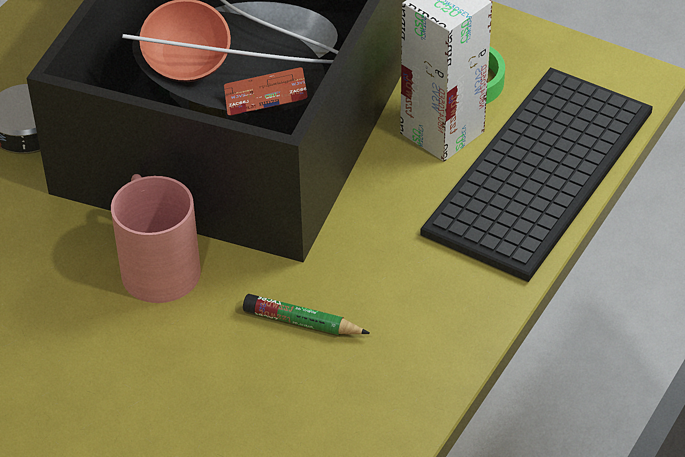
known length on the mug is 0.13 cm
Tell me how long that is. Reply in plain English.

Roughly 0.13 m. The 0.13 cm figure must have the wrong number or unit.

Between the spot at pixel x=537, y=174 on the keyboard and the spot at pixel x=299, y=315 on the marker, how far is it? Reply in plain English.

Close to 0.32 m.

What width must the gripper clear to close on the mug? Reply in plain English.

roughly 0.08 m

